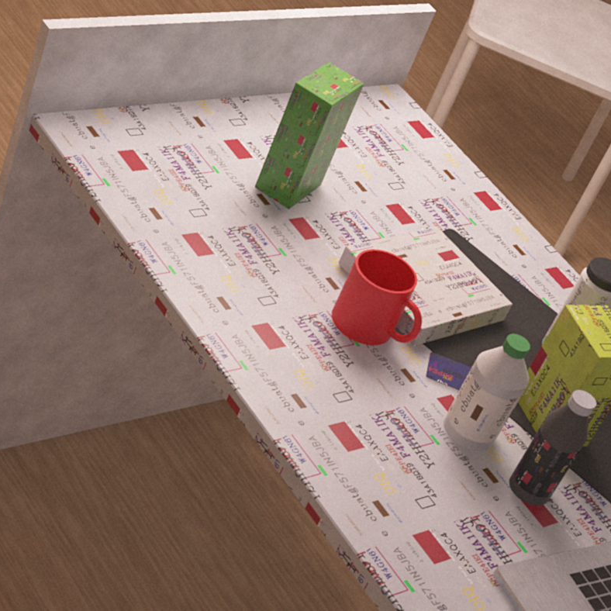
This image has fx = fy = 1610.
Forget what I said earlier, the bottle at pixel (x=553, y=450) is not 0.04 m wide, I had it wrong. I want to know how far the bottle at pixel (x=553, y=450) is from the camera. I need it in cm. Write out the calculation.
True size ≈ 5.3 cm
Opposite edges: (536, 435), (575, 458)
Apparent size = √((575 − 536)² + (458 − 435)²) = 45 px
Distance from the camera = focal length × true size ÷ apparent size = 1610 × 5.3 ÷ 45 = 189.6 cm
